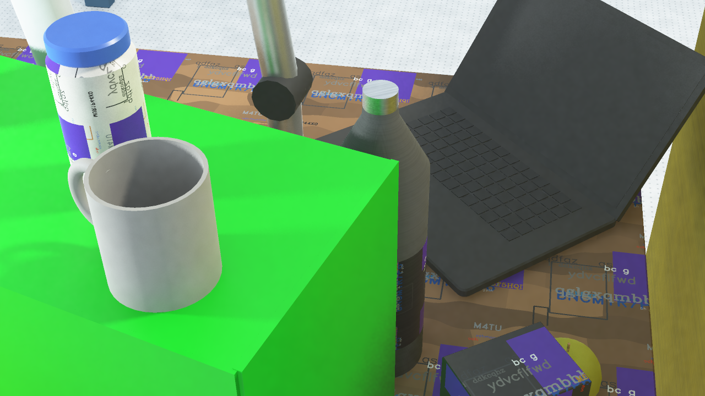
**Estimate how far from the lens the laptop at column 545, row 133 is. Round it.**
1.2 m

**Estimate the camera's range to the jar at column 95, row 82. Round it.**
0.64 m

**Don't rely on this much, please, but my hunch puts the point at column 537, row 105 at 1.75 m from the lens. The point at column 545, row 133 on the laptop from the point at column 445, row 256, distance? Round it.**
0.25 m

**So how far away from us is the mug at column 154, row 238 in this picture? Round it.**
0.58 m

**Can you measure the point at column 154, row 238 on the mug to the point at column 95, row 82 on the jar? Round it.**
0.13 m

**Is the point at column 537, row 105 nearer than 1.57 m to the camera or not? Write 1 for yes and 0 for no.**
1

